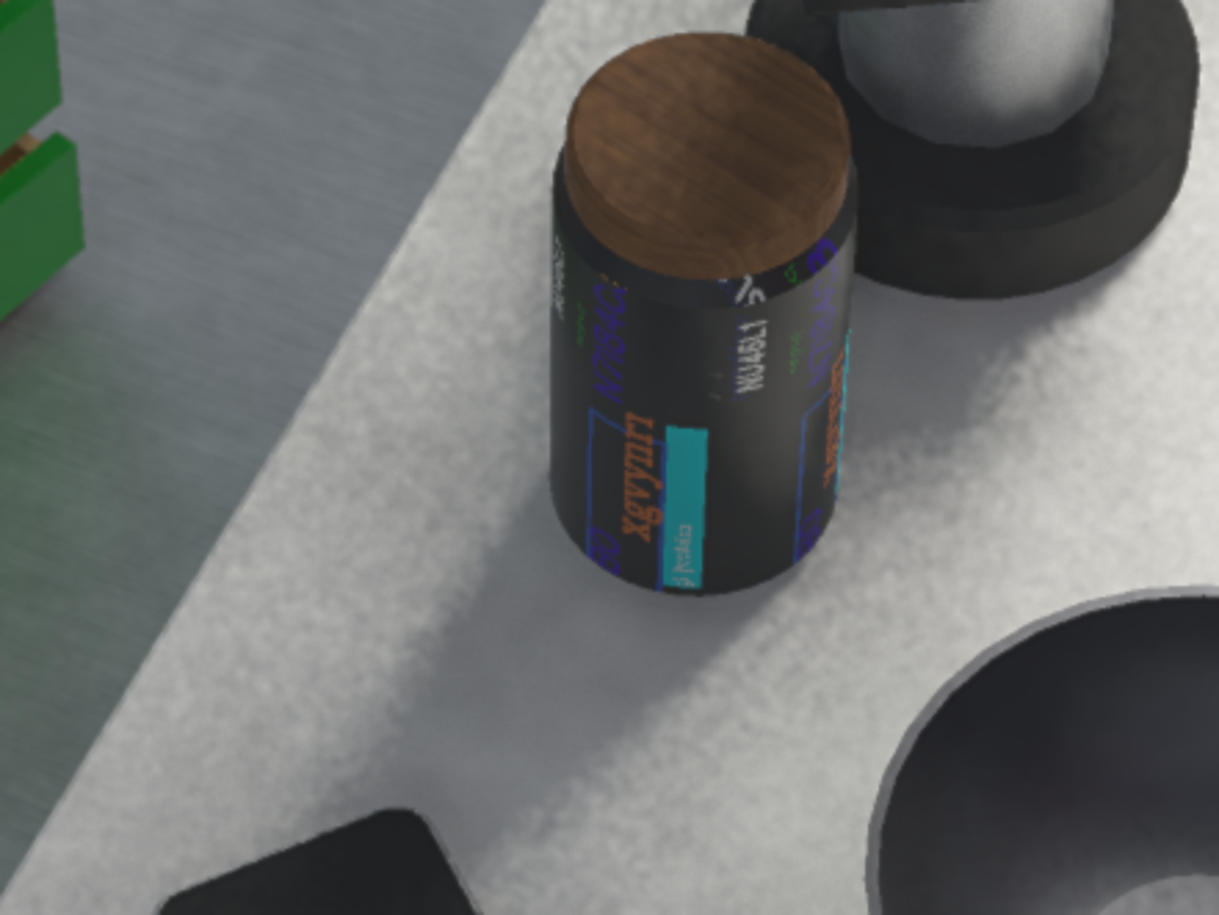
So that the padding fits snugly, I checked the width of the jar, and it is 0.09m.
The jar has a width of 0.09m.
